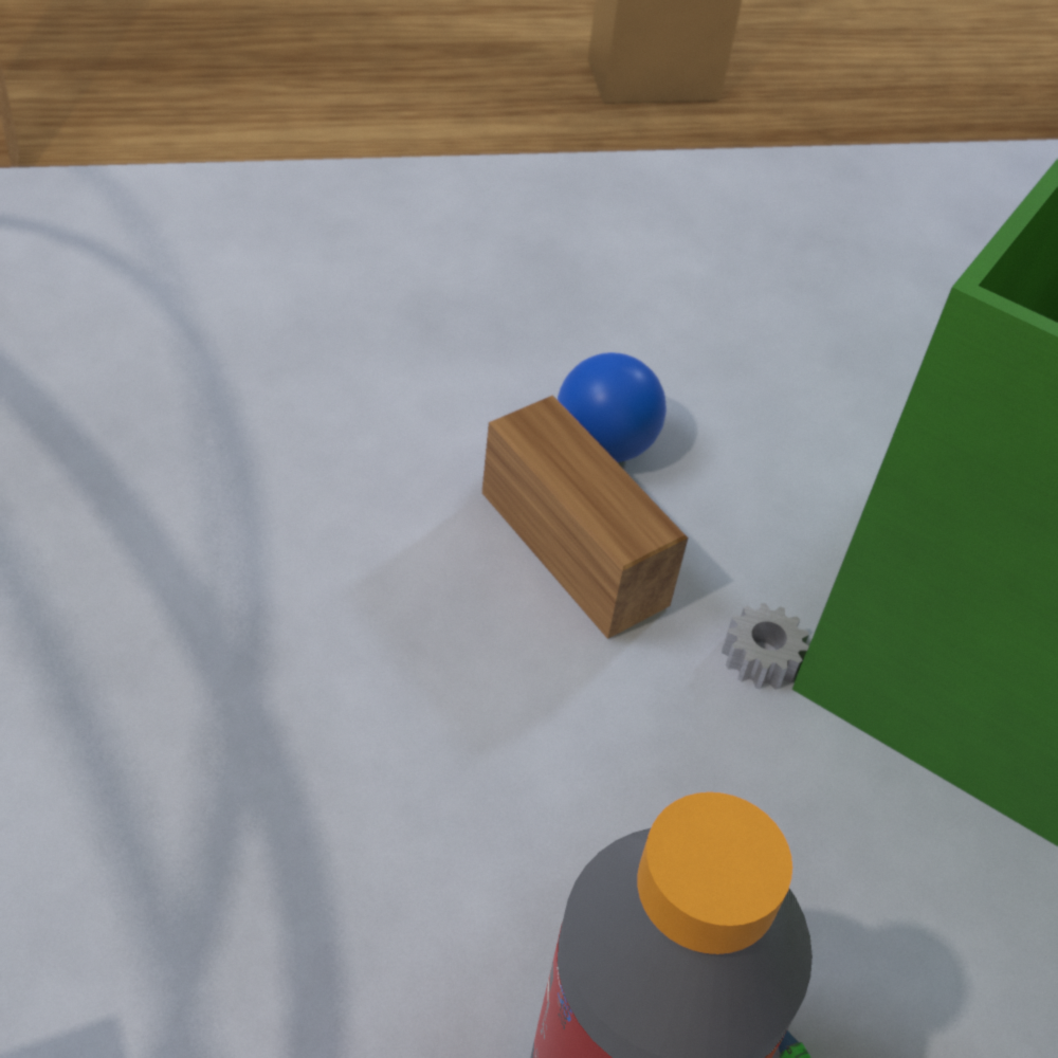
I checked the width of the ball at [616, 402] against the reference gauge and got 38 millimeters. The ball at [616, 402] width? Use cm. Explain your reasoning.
Physical span = 3.8 cm, as given
Answer: 3.8 cm
